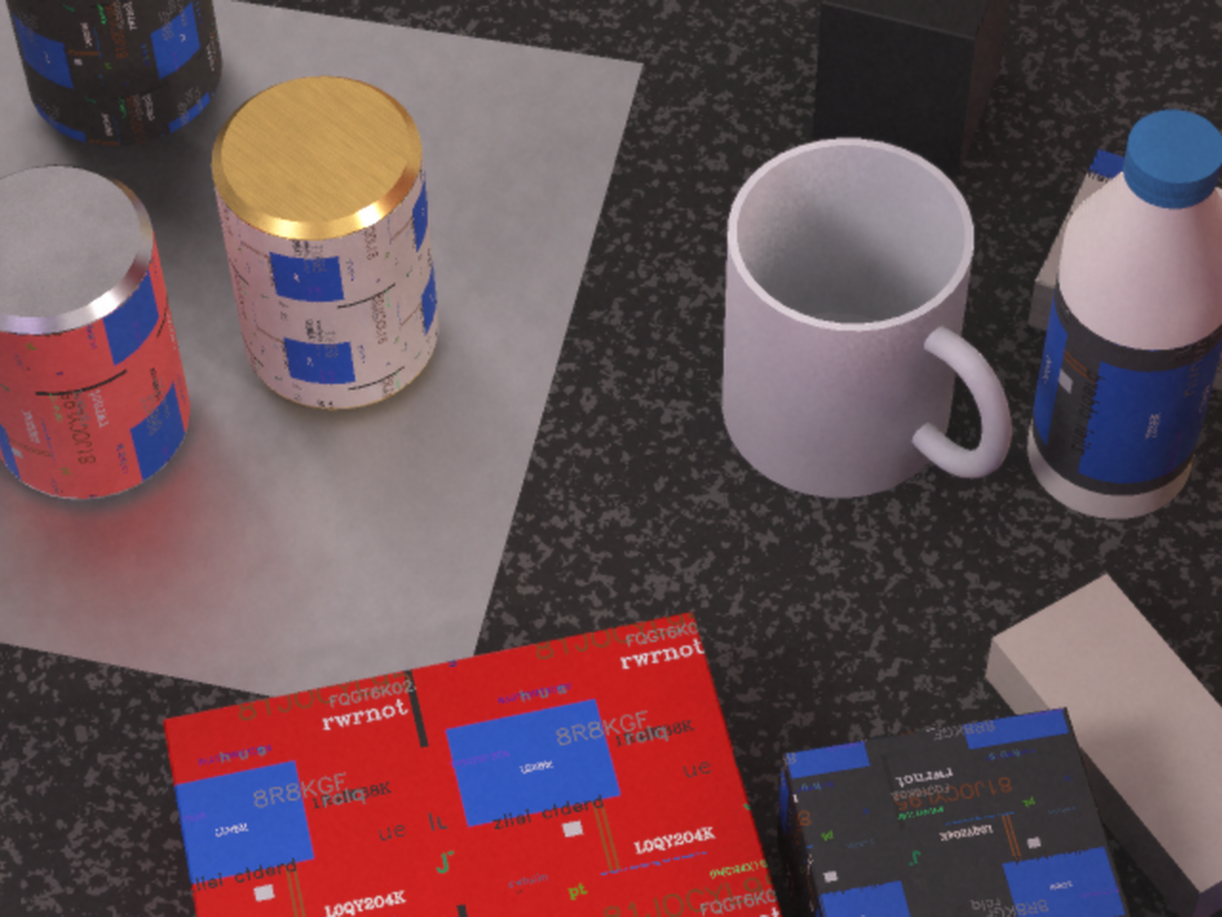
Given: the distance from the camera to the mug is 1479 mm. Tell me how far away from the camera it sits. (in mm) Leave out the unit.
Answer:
1479
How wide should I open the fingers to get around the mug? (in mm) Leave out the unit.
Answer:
113
